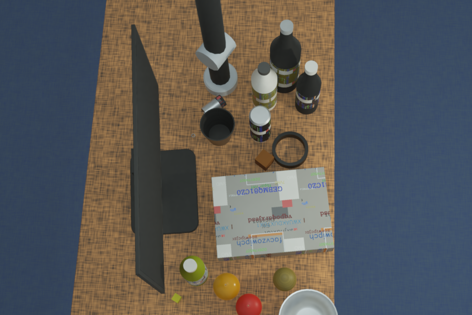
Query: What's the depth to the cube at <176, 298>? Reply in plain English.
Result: The cube at <176, 298> sits 5.4 feet from the camera.
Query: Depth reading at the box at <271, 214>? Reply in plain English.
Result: The box at <271, 214> is at a depth of 5.5 feet.
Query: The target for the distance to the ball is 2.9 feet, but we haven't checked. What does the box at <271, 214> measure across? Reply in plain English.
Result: The width across the box at <271, 214> works out to 0.9 feet.
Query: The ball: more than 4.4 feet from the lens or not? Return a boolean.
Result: true
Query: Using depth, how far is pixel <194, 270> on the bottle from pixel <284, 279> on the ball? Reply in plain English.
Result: A straight line from pixel <194, 270> on the bottle to pixel <284, 279> on the ball would be 0.7 feet long.
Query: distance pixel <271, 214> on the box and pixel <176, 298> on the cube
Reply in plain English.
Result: The straight-line distance between pixel <271, 214> on the box and pixel <176, 298> on the cube is 1 foot.
